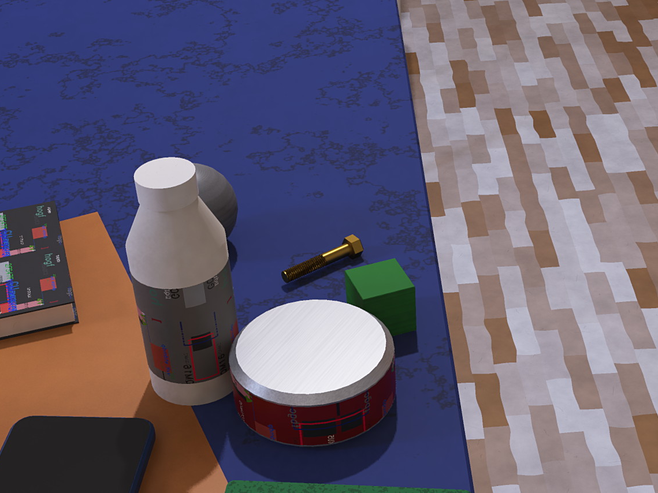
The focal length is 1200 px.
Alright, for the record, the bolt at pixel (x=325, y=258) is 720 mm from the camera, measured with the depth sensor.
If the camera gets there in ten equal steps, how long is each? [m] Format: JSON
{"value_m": 0.072}
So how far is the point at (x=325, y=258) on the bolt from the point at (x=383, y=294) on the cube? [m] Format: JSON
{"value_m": 0.08}
